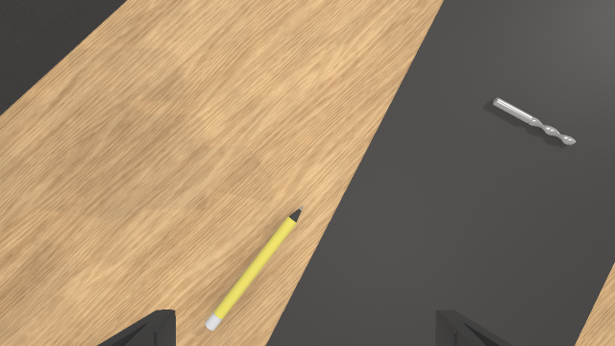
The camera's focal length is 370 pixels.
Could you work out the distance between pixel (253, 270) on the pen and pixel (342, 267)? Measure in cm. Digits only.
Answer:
7.8
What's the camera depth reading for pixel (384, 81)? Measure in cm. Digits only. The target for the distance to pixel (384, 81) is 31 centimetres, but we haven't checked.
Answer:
33.5
